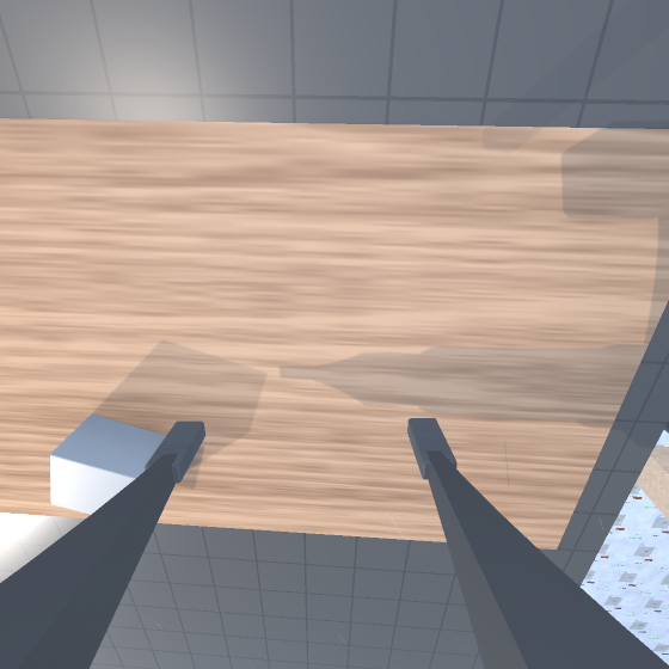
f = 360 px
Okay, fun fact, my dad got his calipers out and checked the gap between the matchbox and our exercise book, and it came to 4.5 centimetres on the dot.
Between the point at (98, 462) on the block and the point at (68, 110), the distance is 15.4 centimetres.
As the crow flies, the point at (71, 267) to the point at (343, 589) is 26.7 centimetres.
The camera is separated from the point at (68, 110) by 13.8 centimetres.
